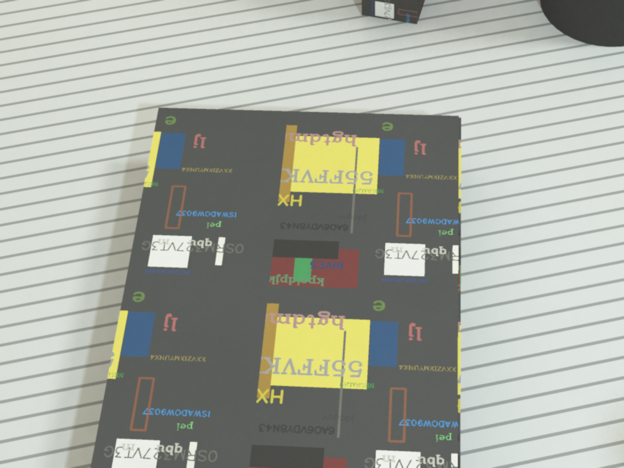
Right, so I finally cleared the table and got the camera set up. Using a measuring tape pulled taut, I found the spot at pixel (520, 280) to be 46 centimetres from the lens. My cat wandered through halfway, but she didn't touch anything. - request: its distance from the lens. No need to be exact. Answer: 46 centimetres
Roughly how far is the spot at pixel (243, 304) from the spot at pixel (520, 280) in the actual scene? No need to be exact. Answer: 10 centimetres
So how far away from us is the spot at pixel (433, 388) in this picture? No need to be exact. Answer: 40 centimetres
